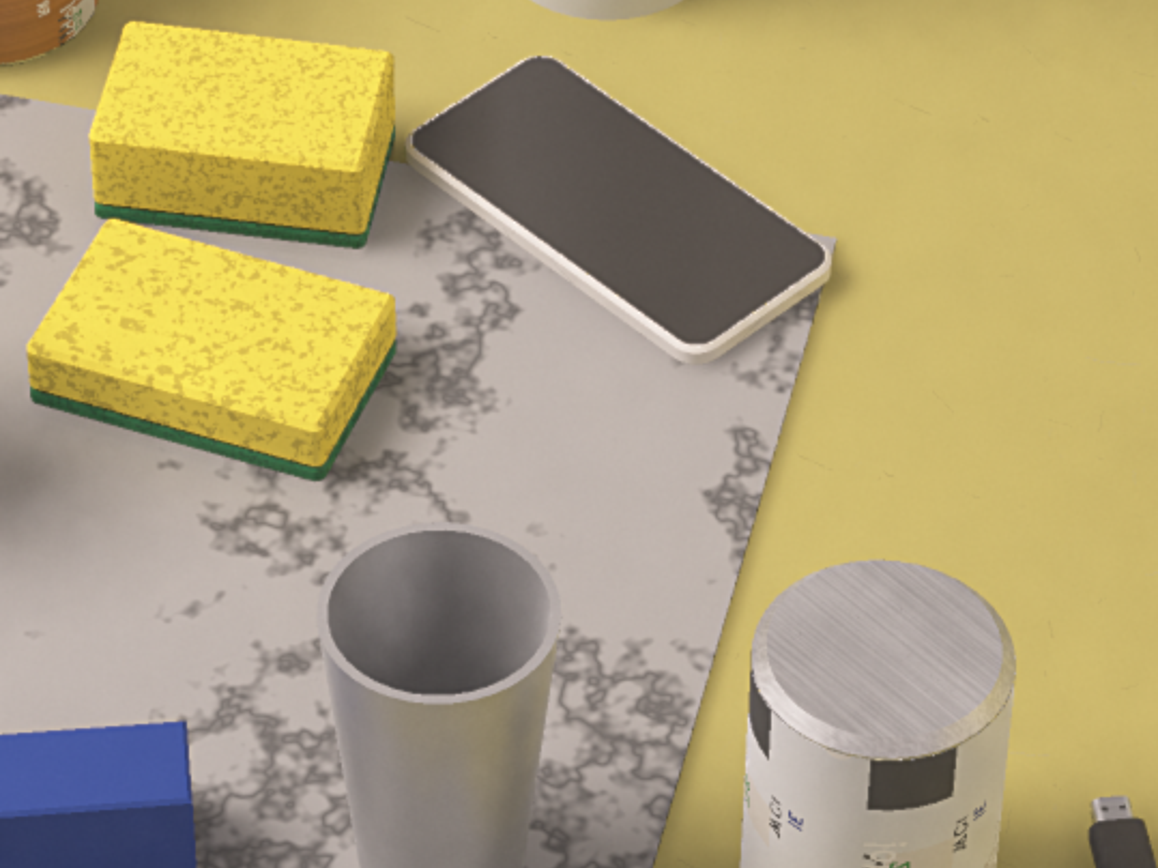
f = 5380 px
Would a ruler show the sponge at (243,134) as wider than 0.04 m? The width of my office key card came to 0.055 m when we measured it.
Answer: yes
